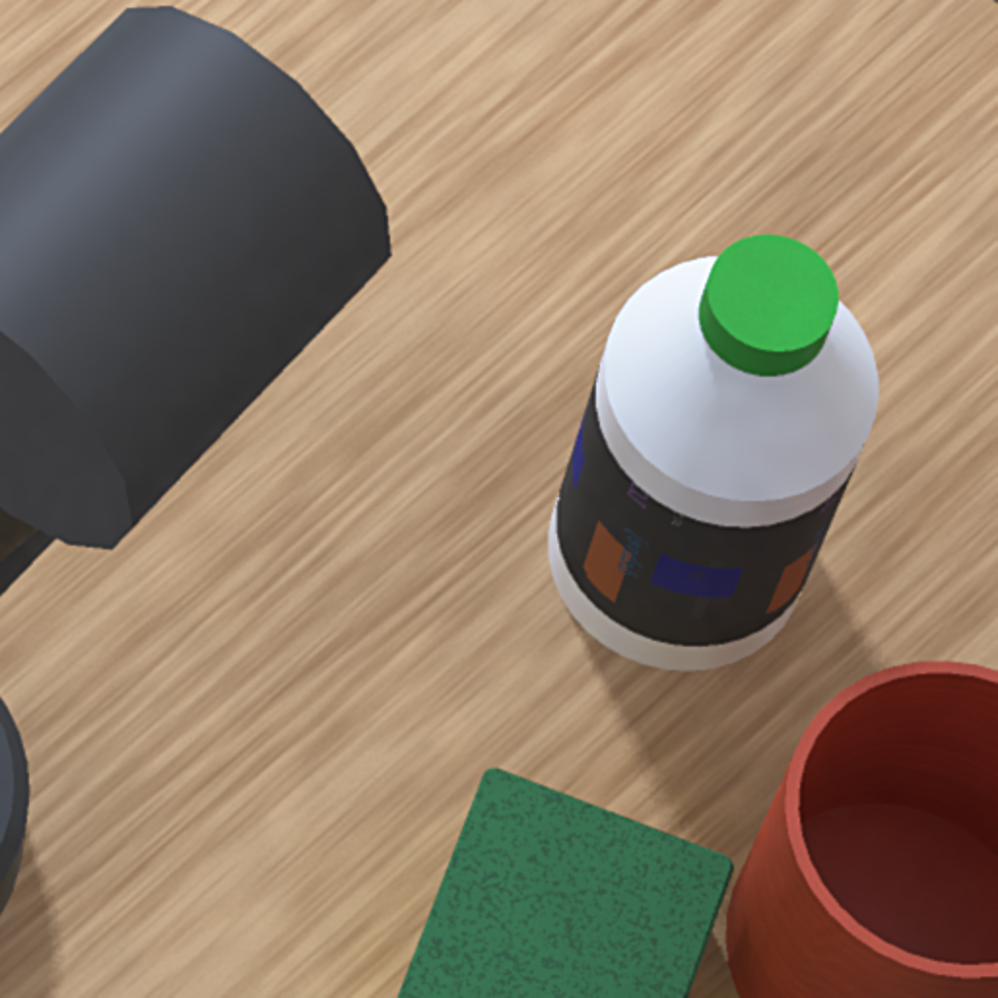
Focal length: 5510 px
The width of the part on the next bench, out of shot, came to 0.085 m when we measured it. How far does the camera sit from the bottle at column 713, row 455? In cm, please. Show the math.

Physical size ≈ 6.3 cm
Opposite edges: (590, 400), (840, 500)
Size in pixels = √((840 - 590)² + (500 - 400)²) = 269 px
Distance = focal length × physical size / size in pixels = 5510 × 6.3 / 269 = 129.0 cm
